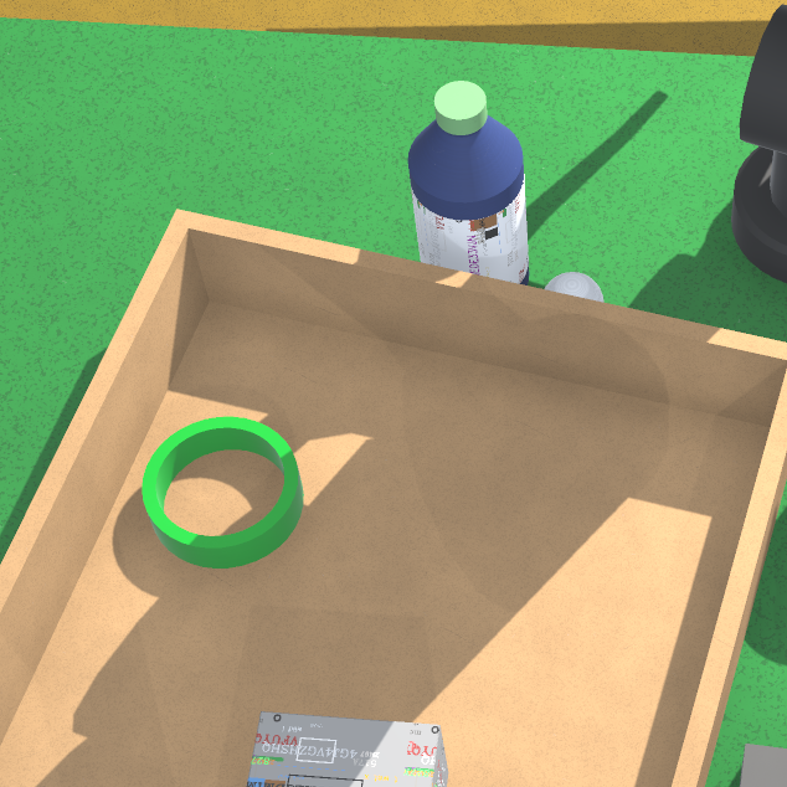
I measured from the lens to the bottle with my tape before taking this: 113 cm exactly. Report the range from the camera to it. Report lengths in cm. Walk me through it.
Depth: about 113.0 cm (your figure)
Answer: 113.0 cm
